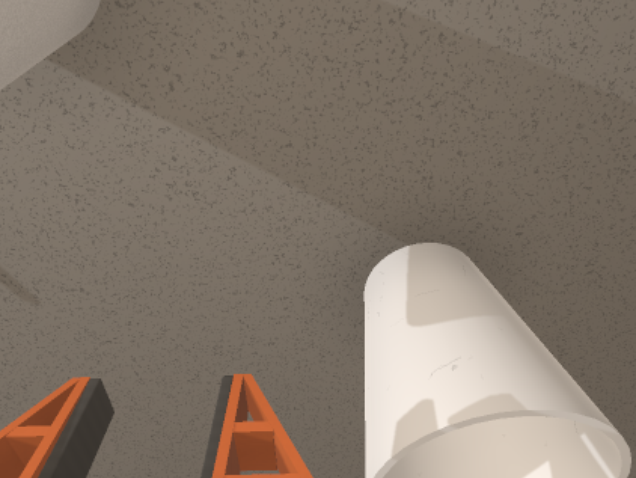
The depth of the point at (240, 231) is 21cm.
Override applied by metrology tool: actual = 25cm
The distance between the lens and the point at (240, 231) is 25cm.
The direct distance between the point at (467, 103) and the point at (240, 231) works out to 14cm.
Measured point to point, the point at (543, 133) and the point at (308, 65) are 13cm apart.
